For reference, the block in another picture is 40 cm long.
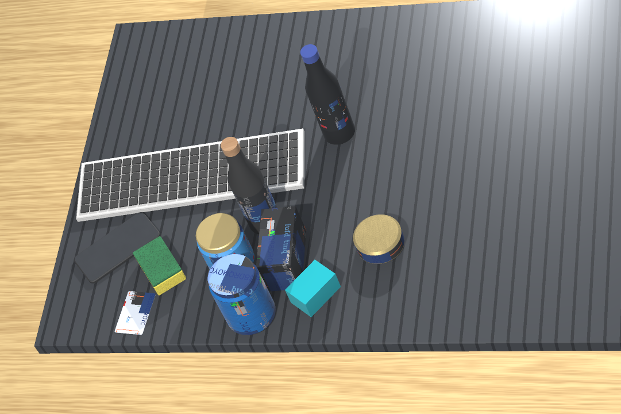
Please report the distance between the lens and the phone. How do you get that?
Real size ≈ 15.4 cm
Endpoints: (82, 272), (151, 223)
Size in the image = √((151 − 82)² + (272 − 223)²) = 85 px
Focal length ≈ 1720 px
Distance from the camera = focal length × real size / size in the image = 1720 × 15.4 / 85 = 311.6 cm
